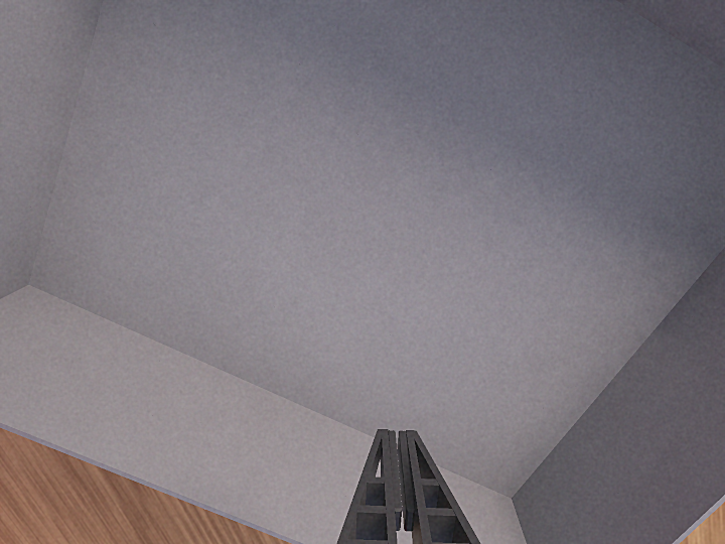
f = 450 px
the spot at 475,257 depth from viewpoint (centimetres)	23
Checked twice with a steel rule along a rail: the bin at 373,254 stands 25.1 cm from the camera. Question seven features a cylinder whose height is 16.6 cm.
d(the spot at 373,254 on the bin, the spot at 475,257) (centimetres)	5.8
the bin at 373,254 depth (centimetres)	25.1
